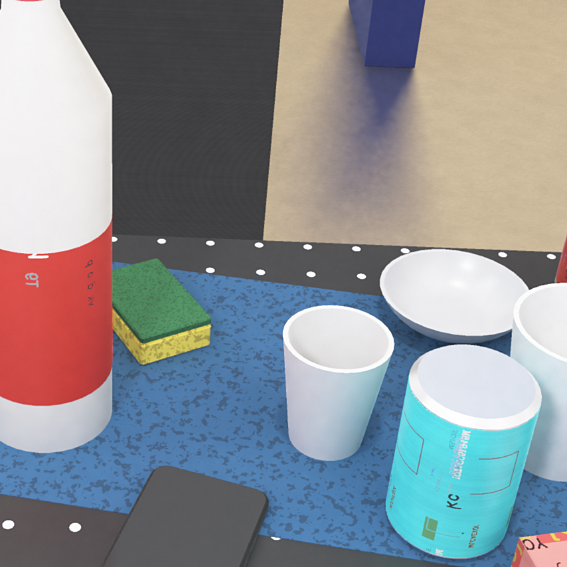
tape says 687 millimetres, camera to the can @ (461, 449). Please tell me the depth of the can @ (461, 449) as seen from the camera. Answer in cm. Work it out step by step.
Depth ~ 68.7 cm (your figure)
So the depth is 68.7 cm.
